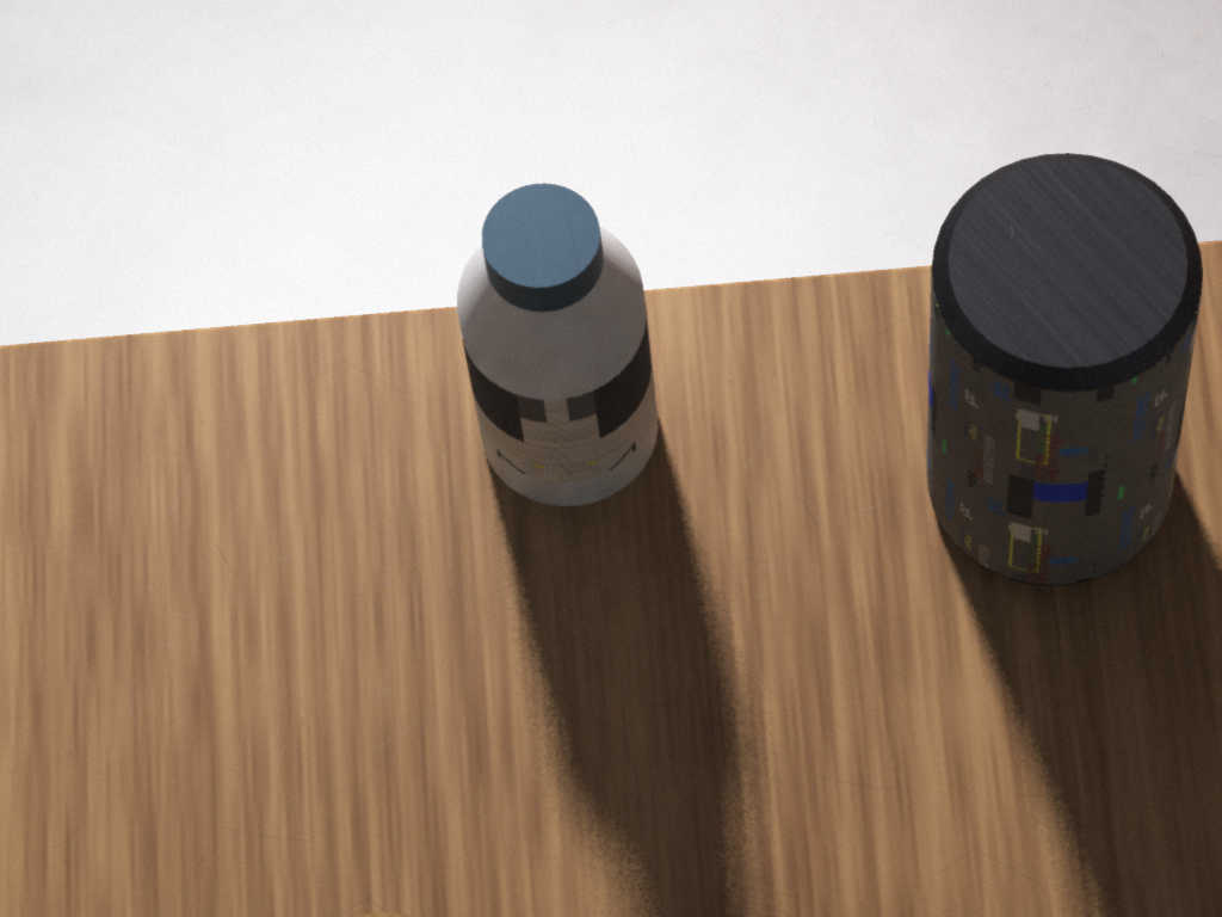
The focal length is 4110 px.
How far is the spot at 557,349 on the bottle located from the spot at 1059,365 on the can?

133 mm

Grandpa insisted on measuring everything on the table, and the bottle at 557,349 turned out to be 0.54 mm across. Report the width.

I think there's been a mix-up: it looks like 47 mm, not 0.54 mm.

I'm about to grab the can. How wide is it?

65 mm

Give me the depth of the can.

989 mm

